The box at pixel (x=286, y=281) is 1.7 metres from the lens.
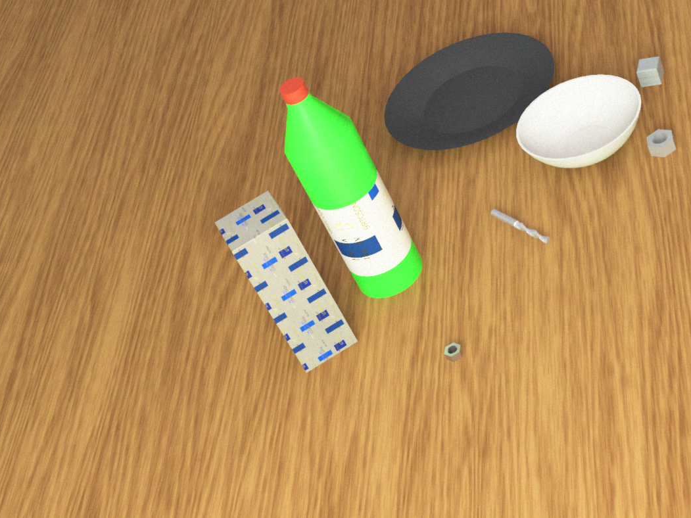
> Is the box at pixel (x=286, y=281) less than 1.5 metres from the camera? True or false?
False.
